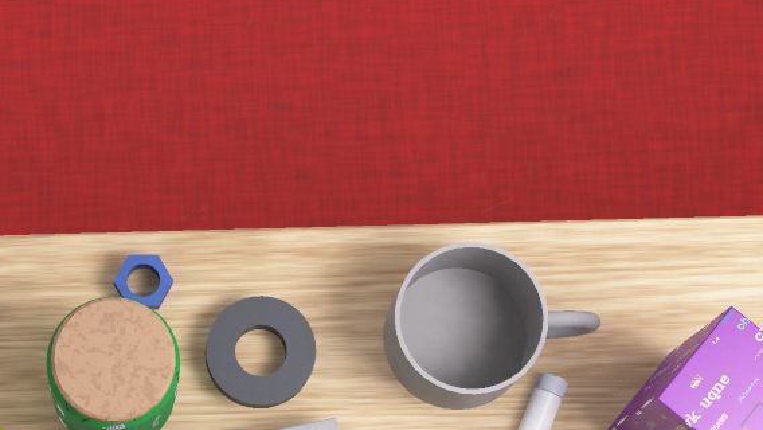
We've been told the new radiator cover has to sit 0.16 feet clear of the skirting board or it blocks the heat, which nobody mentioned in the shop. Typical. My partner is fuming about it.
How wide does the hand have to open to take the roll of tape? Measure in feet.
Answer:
0.2
